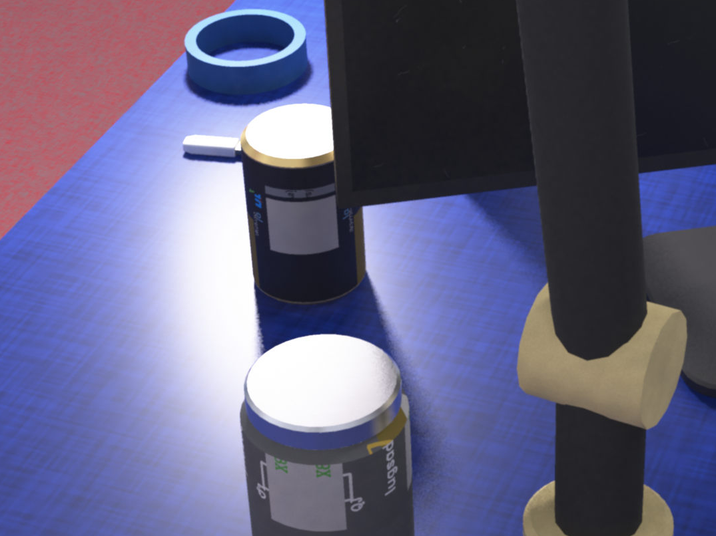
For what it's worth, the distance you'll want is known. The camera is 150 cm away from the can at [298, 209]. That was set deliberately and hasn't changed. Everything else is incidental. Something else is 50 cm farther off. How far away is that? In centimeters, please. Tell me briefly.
Going by the figure you gave, it's 200 cm.
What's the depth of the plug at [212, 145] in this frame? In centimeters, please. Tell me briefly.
The camera sees the plug at [212, 145] at a depth of 174.3 cm.
